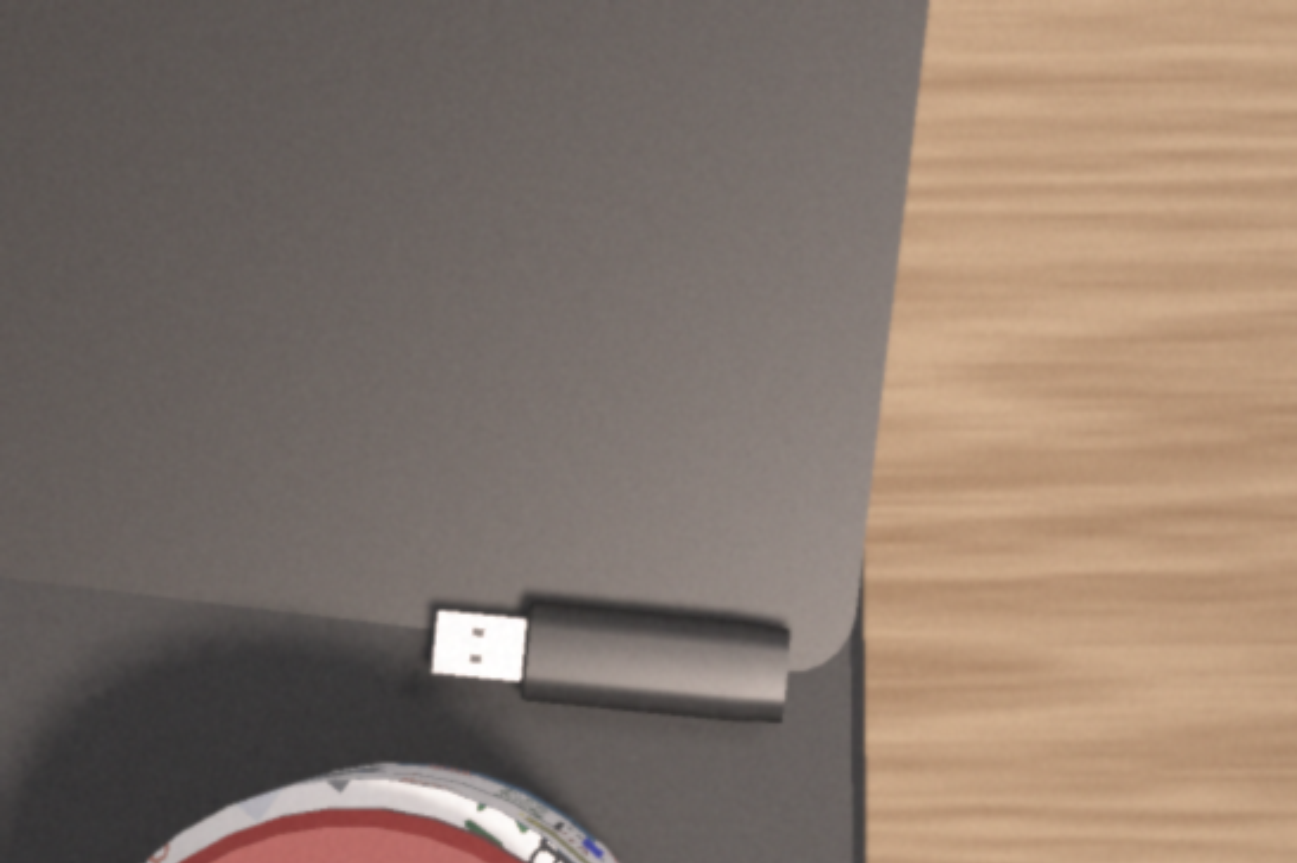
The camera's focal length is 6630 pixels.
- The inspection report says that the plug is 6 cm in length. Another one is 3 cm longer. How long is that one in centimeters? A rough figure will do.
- That would be 9 cm.
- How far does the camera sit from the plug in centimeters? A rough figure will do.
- That's 112 cm.
